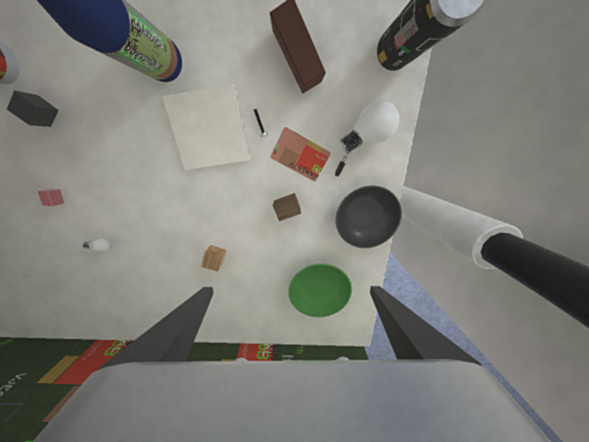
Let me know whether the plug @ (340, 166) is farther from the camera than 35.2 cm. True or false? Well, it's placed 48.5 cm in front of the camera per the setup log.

True.

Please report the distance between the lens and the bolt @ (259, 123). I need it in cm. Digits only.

45.7

